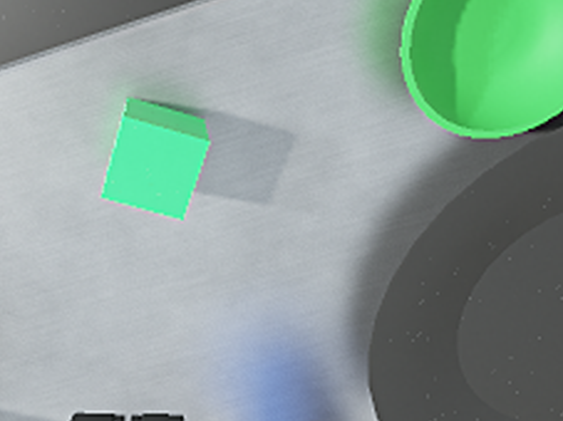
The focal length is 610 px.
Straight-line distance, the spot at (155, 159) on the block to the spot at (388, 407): 187 mm.
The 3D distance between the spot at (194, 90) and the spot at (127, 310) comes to 118 mm.
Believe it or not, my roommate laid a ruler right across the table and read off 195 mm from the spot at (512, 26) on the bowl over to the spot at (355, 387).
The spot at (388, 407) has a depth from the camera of 333 mm.
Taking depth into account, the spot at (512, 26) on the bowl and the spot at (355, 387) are 195 mm apart.
